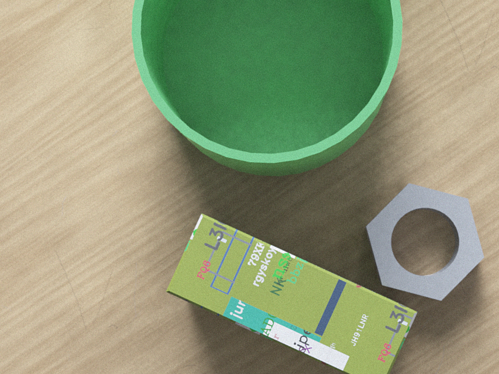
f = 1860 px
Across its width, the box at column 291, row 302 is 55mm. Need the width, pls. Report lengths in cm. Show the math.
Physical span ~ 5.5 cm (from the question)
So the width is 5.5 cm.
